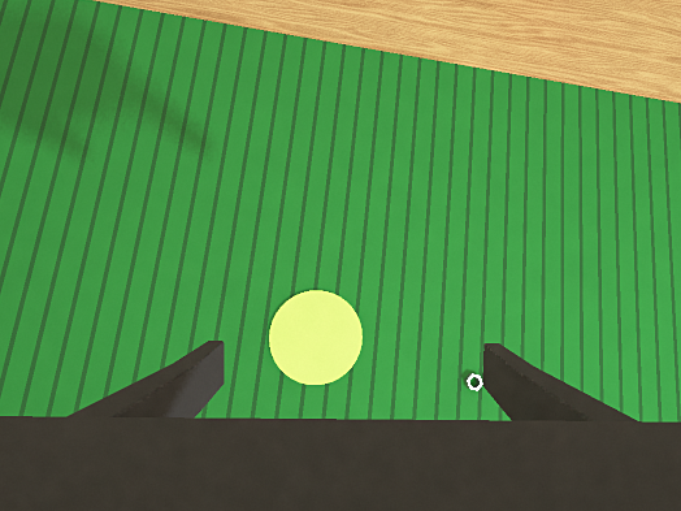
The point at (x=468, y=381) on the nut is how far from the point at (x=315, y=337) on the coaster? 17.2 cm
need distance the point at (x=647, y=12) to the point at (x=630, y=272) 167.5 cm
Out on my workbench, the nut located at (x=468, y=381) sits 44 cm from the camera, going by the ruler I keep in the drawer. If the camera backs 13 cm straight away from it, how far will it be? 57 cm
